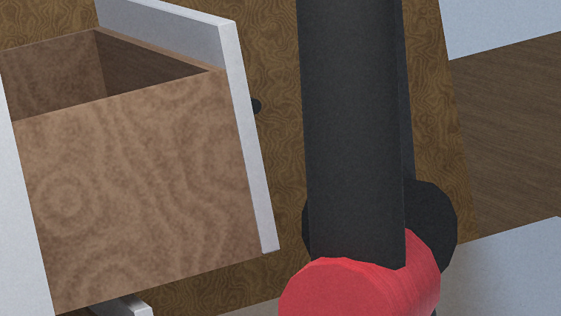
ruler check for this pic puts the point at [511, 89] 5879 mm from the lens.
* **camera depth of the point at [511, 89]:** 5879 mm
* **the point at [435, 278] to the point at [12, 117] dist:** 433 mm
